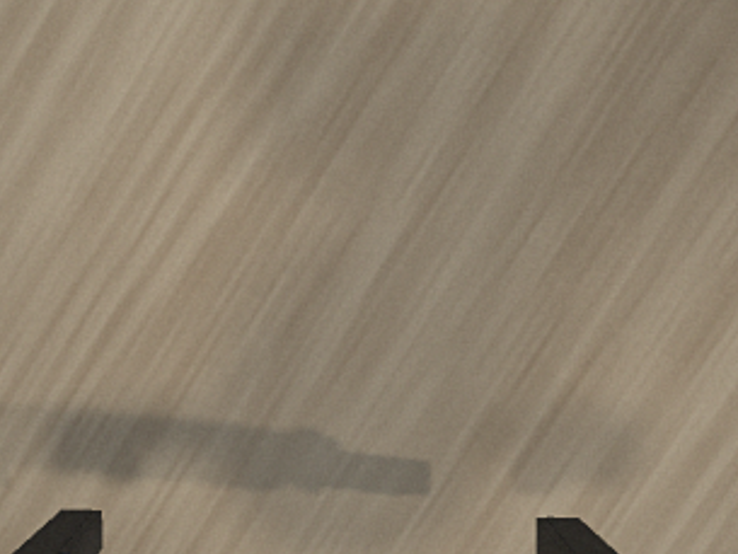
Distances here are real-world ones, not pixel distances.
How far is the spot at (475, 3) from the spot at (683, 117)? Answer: Roughly 0.067 m in a straight line.
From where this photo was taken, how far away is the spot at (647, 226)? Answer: 0.164 m.
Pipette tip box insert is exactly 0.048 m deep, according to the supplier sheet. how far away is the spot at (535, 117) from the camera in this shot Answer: I'd say 0.158 m.
